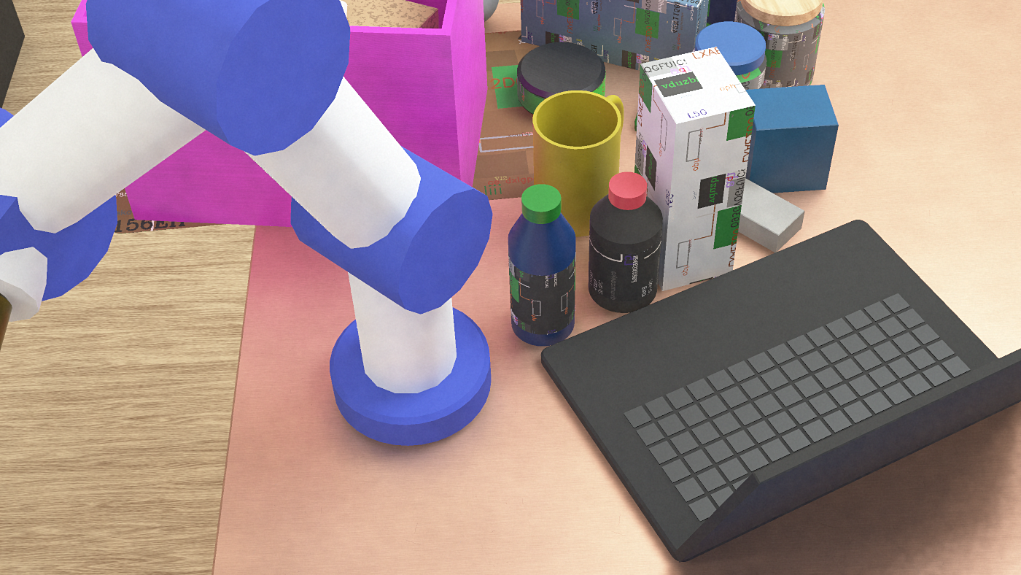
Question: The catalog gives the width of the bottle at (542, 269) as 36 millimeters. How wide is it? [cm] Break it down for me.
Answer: True size: about 3.6 cm (given)
No estimate is needed, so the answer is 3.6 cm.
